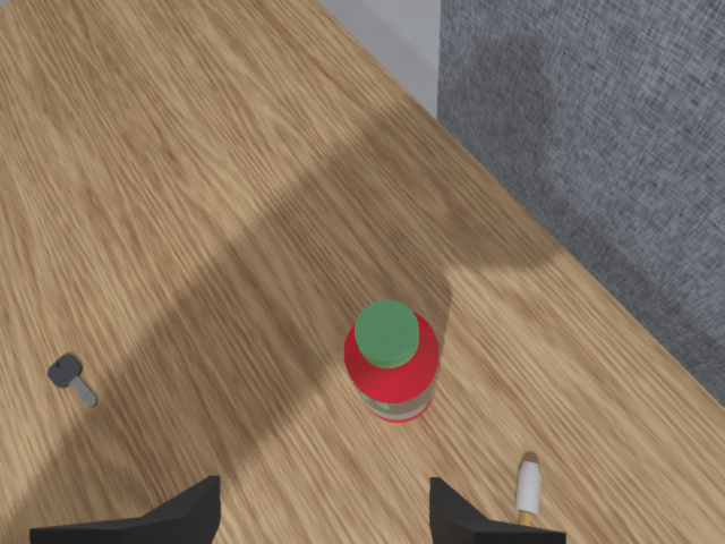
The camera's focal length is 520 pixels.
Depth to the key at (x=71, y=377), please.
around 37.2 centimeters
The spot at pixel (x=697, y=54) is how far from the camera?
around 59.2 centimeters
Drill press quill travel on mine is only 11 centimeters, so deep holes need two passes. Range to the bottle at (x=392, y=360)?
around 23.4 centimeters
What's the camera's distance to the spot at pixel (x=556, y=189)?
around 98.7 centimeters
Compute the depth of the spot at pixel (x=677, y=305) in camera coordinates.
around 87.4 centimeters
